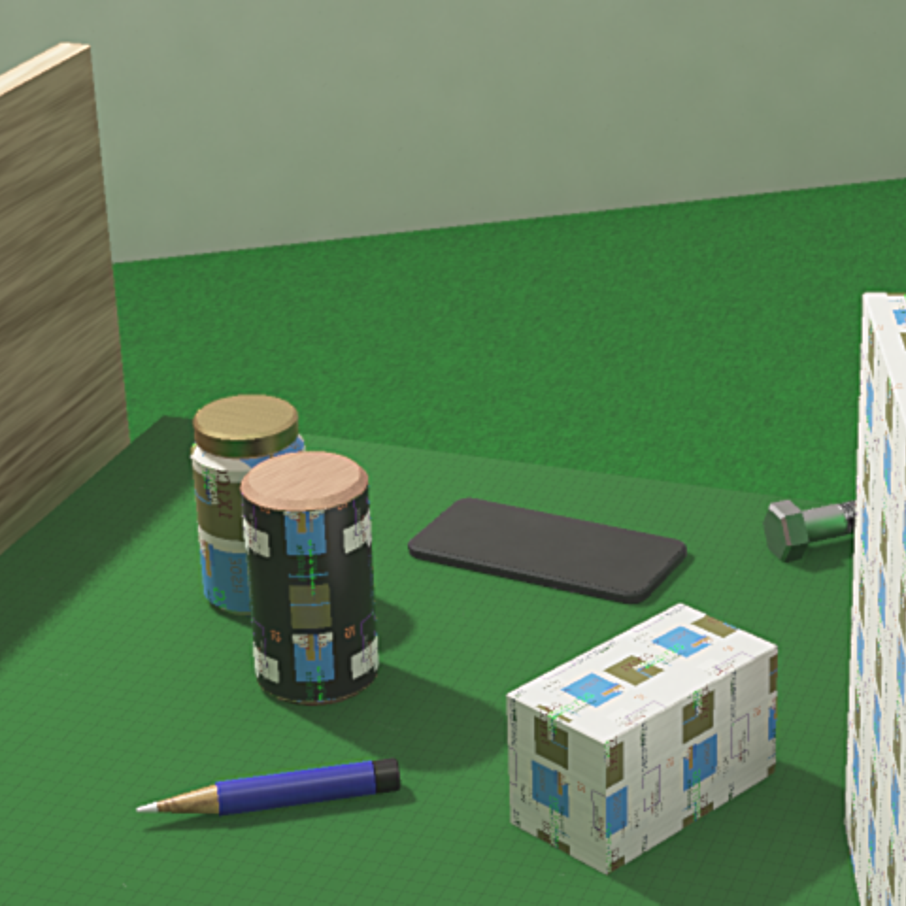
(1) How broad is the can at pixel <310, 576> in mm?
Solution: 64mm
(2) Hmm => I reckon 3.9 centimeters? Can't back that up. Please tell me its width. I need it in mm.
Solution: 64mm
